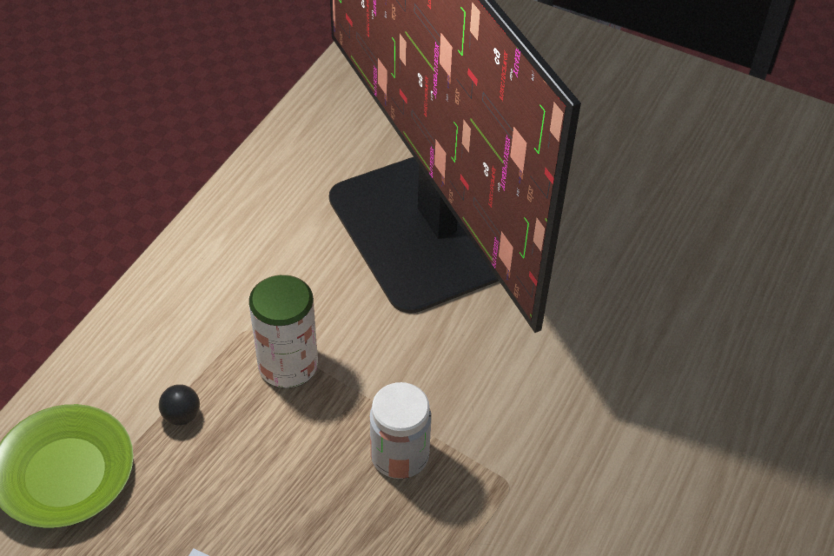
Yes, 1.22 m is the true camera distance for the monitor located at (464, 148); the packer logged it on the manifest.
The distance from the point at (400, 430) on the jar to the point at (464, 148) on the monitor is 0.29 m.
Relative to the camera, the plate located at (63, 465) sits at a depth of 1.23 m.
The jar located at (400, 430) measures 0.06 m across.
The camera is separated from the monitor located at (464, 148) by 1.22 m.
